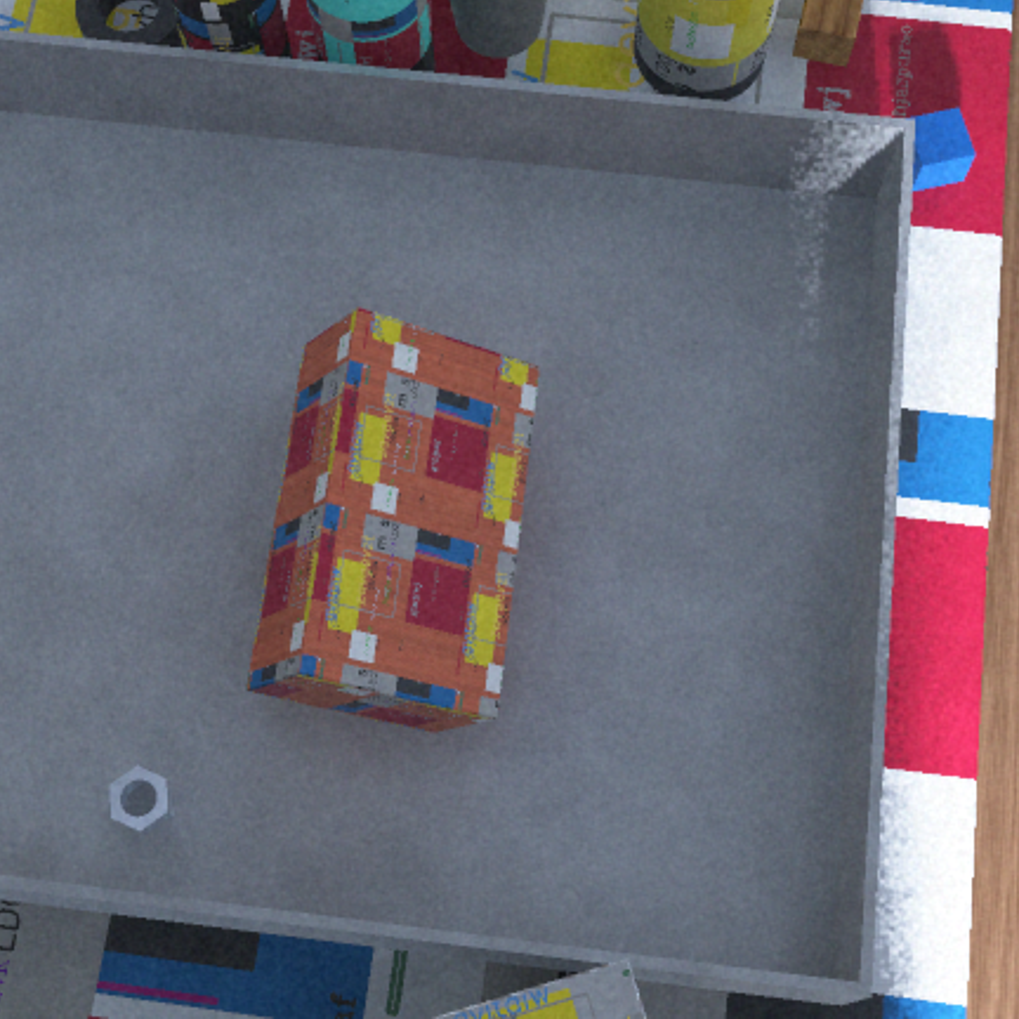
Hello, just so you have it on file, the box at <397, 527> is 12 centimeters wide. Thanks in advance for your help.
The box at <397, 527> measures 12 centimeters across.
